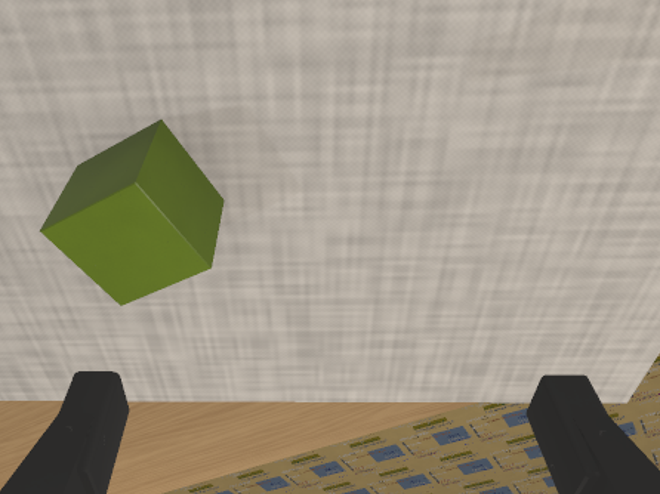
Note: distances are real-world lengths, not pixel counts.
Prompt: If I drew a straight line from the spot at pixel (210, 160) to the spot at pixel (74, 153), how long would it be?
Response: 6.5 cm

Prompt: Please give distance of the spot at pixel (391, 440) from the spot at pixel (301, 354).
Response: 168.1 cm

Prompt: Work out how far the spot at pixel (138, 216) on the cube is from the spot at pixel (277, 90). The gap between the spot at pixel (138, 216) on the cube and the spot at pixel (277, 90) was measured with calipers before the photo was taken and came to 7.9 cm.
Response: 7.9 cm

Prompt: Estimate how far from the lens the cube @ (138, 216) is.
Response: 20.9 cm

